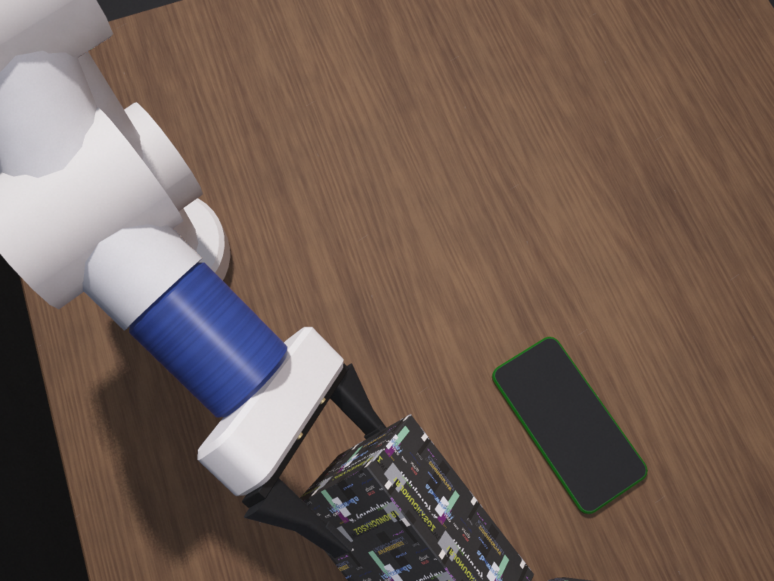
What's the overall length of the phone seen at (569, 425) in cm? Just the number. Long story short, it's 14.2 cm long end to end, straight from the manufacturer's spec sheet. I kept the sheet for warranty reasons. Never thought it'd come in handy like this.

14.2

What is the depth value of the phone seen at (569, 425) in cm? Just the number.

65.4

